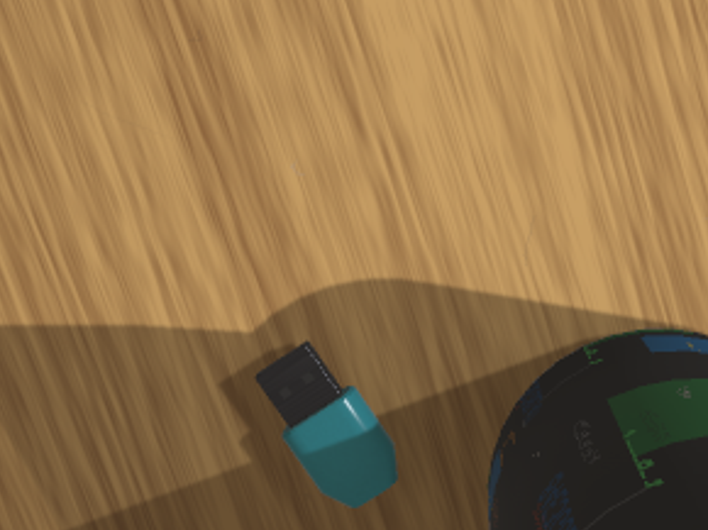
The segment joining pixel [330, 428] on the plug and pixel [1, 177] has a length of 7.8cm.
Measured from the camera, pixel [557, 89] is 24.5cm away.
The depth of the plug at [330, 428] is 24.8cm.
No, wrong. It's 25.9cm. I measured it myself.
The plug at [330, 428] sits 25.9cm from the camera.
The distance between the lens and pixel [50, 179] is 26.7cm.
